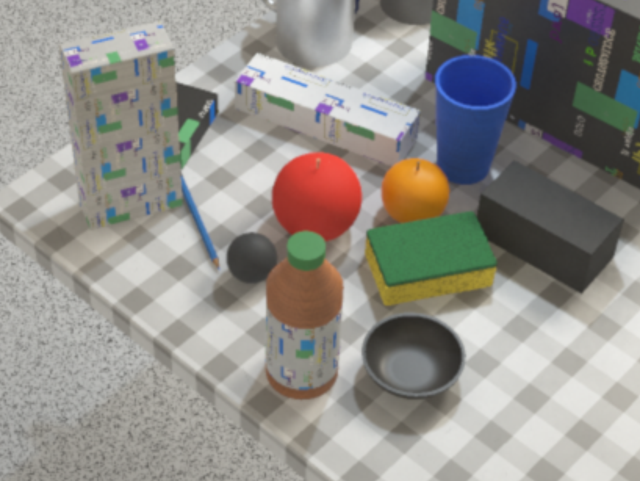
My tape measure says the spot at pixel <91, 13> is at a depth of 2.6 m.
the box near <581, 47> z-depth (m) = 1.35
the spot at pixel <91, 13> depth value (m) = 2.6
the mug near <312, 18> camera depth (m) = 1.46
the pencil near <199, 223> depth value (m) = 1.35
